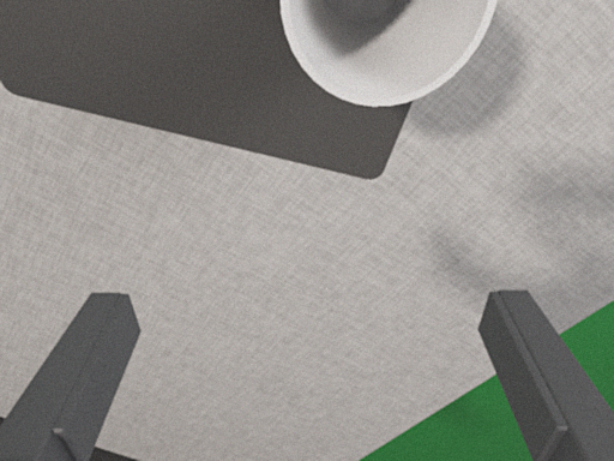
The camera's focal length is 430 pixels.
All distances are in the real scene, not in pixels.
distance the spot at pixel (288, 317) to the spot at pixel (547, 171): 23.5 cm
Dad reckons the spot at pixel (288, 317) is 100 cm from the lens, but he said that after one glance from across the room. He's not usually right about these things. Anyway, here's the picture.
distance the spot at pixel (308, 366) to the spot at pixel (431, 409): 15.2 cm
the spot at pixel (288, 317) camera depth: 38.7 cm
